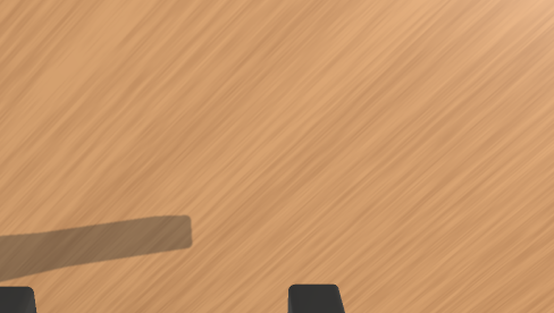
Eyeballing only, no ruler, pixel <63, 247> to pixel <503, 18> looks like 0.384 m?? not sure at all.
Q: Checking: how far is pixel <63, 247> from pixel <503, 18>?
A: ~0.099 m.
